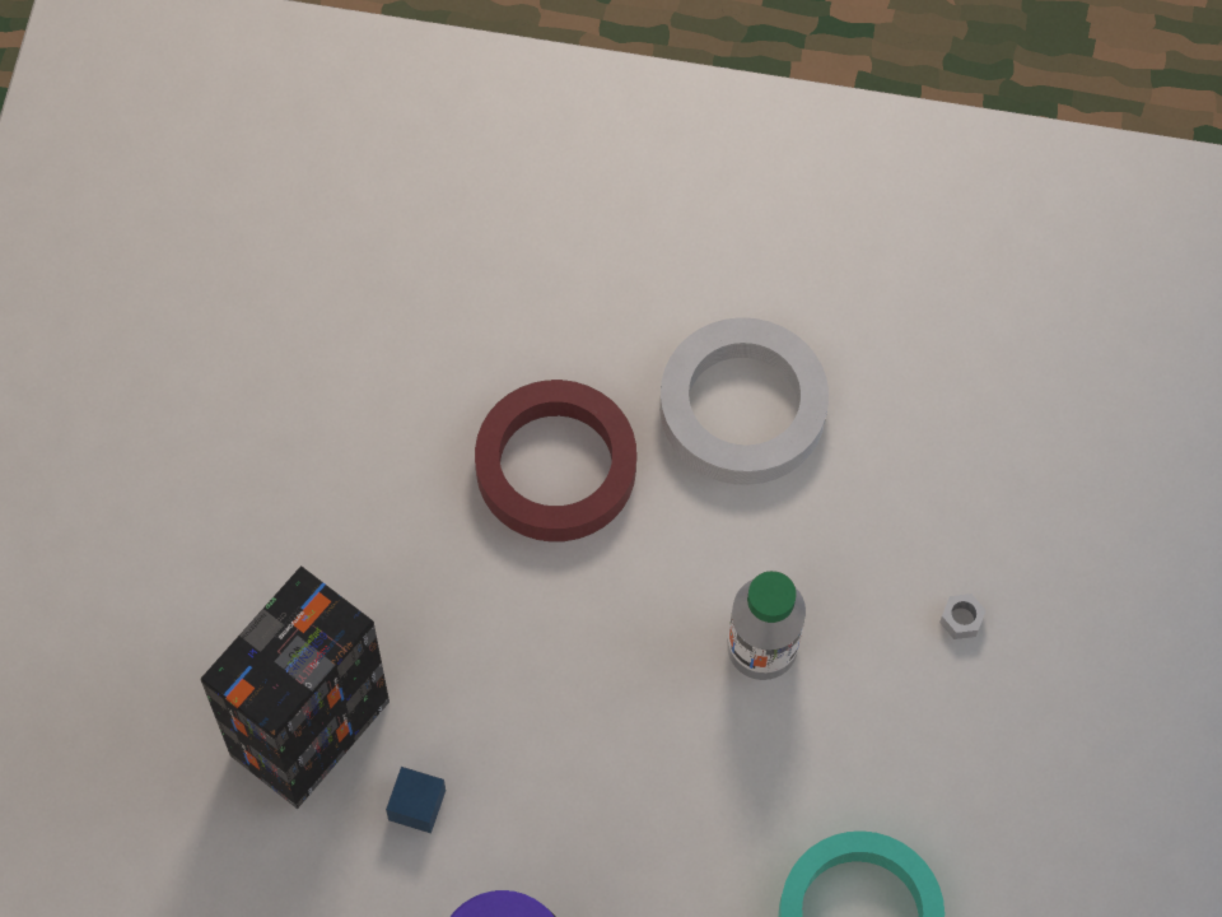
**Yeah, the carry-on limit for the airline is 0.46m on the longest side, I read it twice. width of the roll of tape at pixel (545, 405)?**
0.11m

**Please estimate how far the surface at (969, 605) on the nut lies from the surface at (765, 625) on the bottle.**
0.16m

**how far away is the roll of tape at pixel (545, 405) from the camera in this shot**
1.88m

